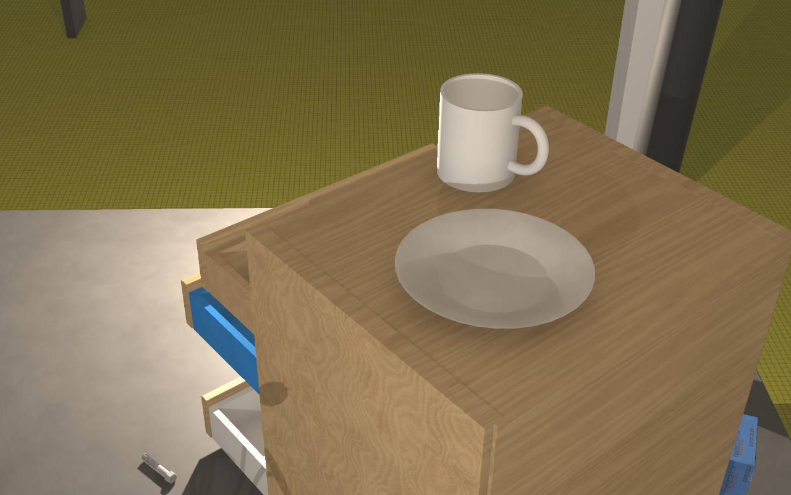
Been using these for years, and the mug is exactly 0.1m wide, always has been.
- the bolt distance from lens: 1.24m
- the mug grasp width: 0.1m
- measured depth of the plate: 0.85m
